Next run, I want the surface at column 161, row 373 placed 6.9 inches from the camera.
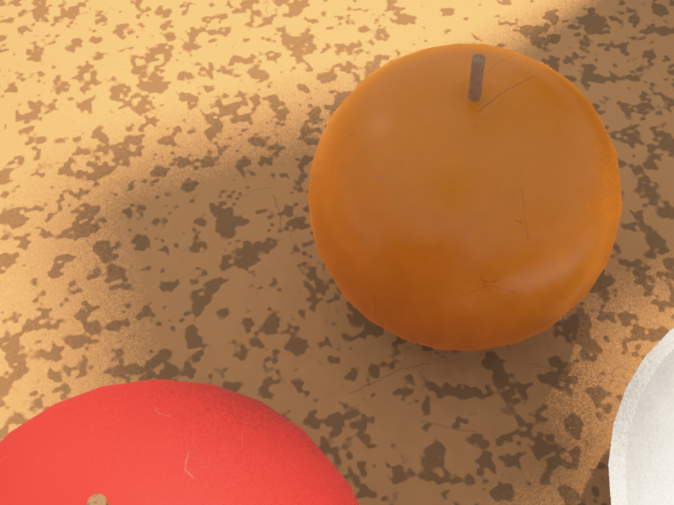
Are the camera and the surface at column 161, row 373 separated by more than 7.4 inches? yes
